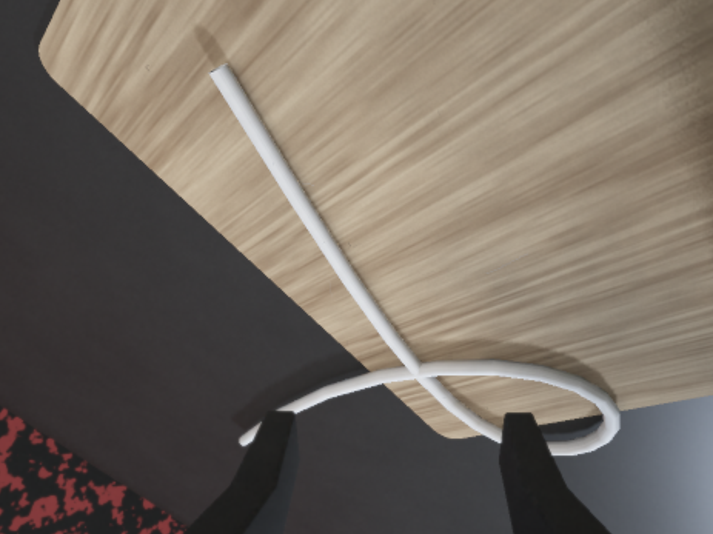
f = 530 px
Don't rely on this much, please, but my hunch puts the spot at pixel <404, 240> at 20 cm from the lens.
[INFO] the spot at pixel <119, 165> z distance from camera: 19.3 cm
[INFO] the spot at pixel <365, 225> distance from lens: 16.5 cm
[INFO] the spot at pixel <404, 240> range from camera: 16.3 cm
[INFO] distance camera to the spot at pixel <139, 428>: 36.8 cm
